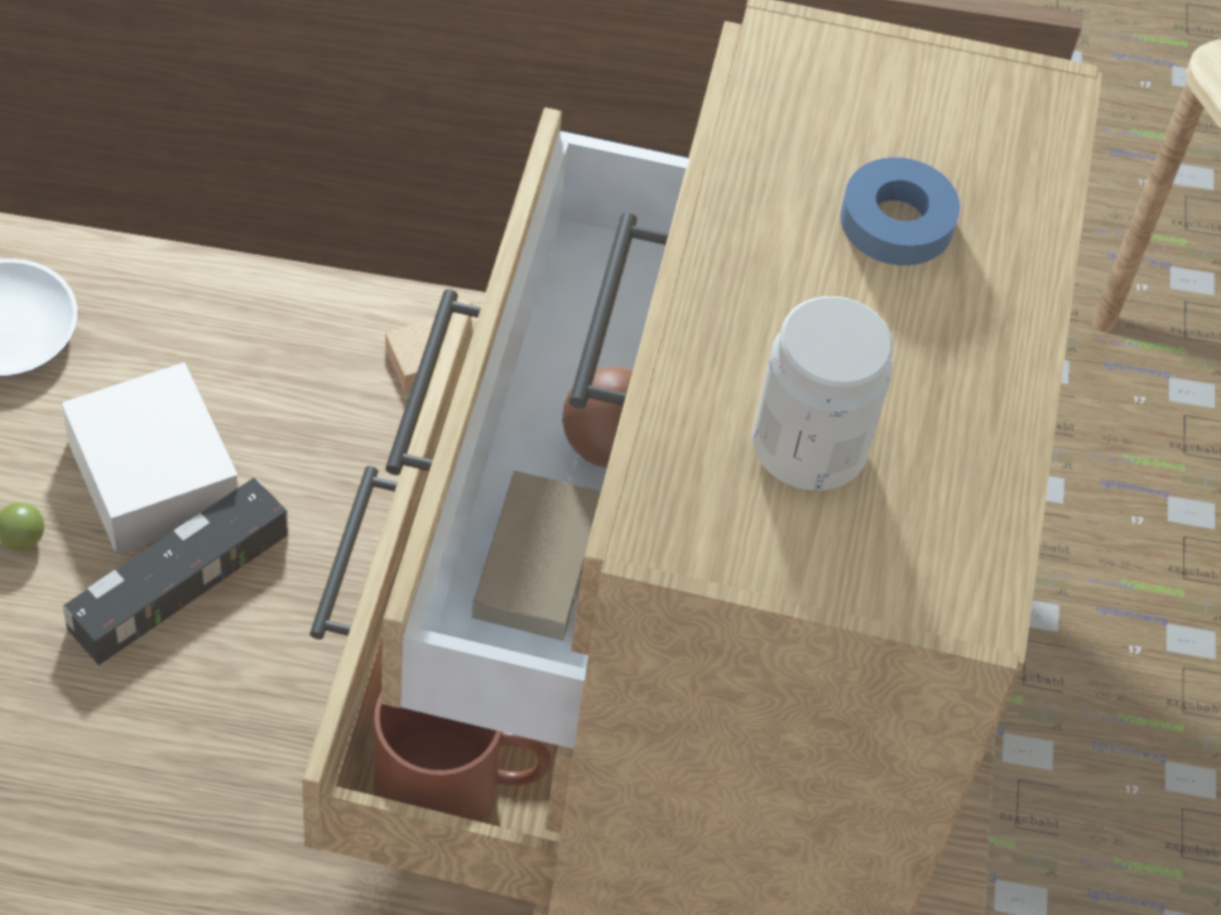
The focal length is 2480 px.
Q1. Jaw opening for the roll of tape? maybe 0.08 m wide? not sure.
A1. 0.07 m

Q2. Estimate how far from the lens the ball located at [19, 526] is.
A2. 1.98 m

